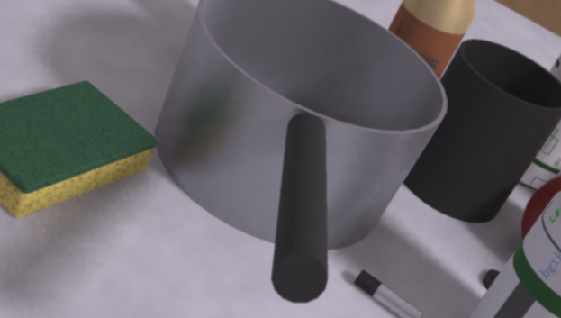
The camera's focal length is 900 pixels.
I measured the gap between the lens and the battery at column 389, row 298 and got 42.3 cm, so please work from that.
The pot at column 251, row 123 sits 40.2 cm from the camera.
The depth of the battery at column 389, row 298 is 42.3 cm.
